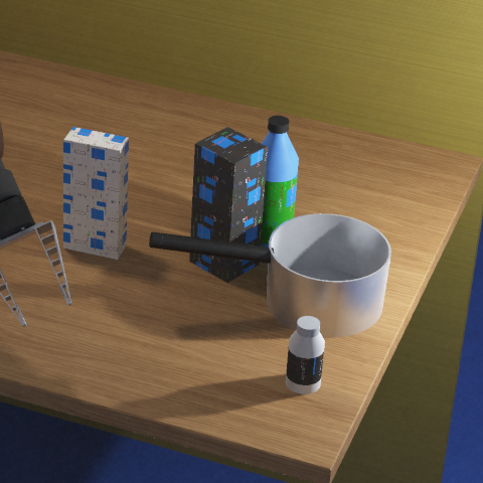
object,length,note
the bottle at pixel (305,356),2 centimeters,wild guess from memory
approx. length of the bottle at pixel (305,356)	11 centimeters
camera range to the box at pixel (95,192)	257 centimeters
